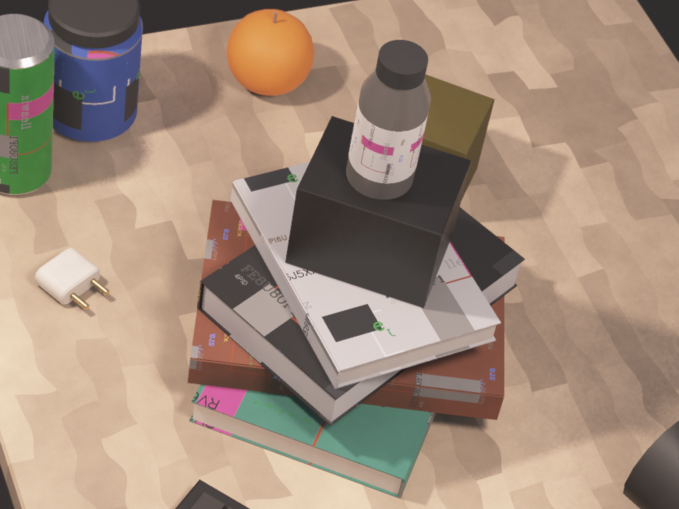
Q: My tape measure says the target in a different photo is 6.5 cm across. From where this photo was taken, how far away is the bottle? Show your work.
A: Actual span ≈ 4.2 cm
Edges: (356, 112), (424, 126)
Apparent span = √((424 − 356)² + (126 − 112)²) = 69 px
Focal length ≈ 1960 px
Distance from the camera = focal length × actual span / apparent span = 1960 × 4.2 / 69 = 119.3 cm
